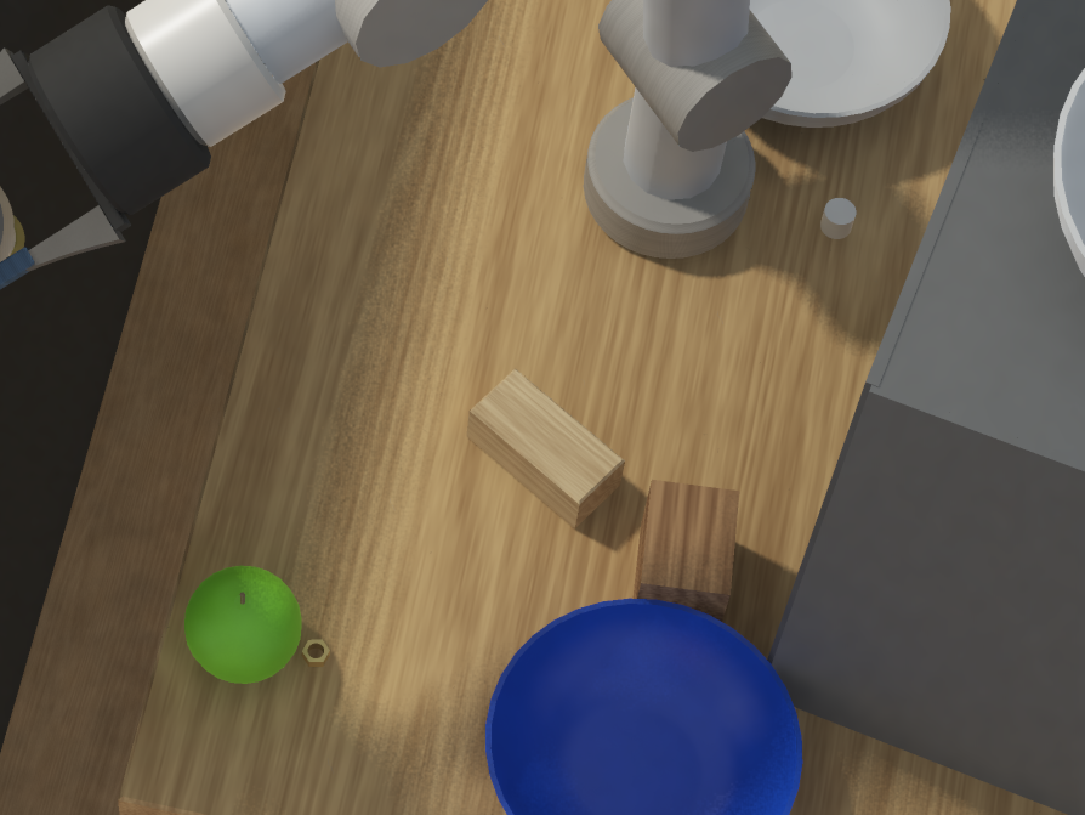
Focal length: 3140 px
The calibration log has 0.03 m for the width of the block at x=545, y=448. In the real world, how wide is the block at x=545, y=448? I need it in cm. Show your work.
Physical size ≈ 3.0 cm (given)
No estimate is needed, so the answer is 3.0 cm.
